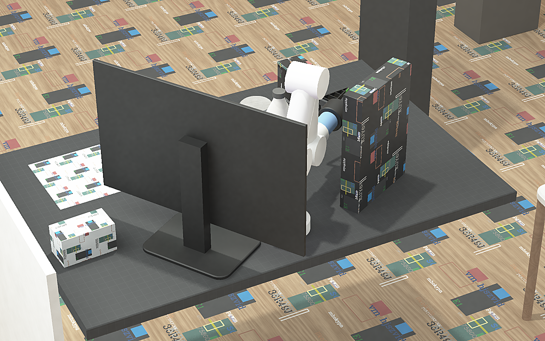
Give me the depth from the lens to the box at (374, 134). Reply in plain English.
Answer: The camera depth at the box at (374, 134) is 2.9 meters.
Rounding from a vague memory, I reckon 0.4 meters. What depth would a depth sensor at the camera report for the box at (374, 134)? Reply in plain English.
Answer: The camera sees the box at (374, 134) at a depth of 2.9 meters.
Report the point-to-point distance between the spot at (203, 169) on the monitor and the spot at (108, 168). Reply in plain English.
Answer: The distance from the spot at (203, 169) on the monitor to the spot at (108, 168) is 0.3 meters.
